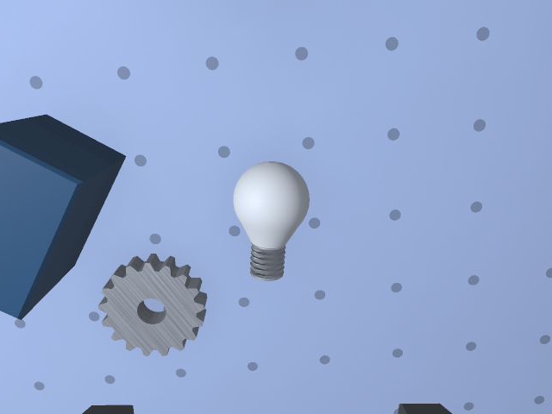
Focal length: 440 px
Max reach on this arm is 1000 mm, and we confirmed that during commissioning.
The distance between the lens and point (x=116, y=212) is 157 mm.
